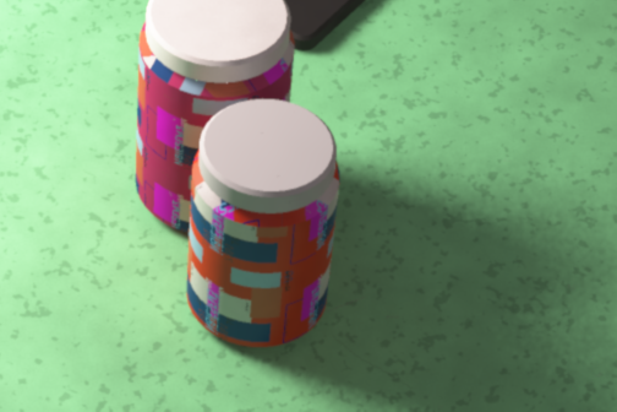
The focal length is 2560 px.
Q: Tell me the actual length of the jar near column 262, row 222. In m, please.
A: ~0.13 metres
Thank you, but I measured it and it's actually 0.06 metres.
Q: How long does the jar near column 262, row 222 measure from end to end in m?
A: 0.06 metres
